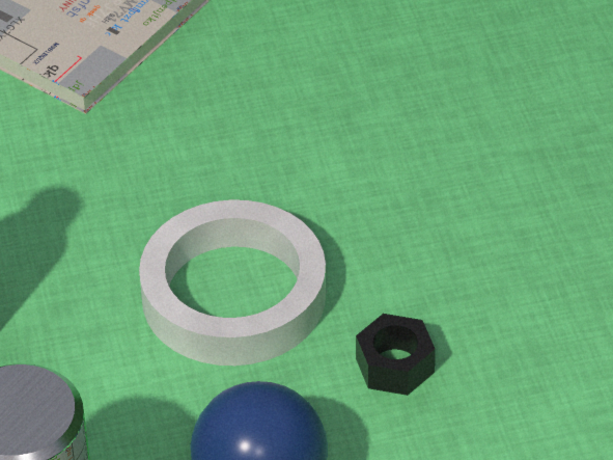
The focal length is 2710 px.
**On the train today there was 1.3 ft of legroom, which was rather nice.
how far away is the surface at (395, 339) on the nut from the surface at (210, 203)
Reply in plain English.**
A straight line from the surface at (395, 339) on the nut to the surface at (210, 203) would be 0.5 ft long.

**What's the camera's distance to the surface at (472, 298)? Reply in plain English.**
The distance between the lens and the surface at (472, 298) is 5 ft.

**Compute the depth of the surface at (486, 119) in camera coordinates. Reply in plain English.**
The distance from the camera to the surface at (486, 119) is 5.4 ft.

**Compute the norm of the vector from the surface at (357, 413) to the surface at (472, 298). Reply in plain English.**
From the surface at (357, 413) to the surface at (472, 298) it is 0.3 ft.

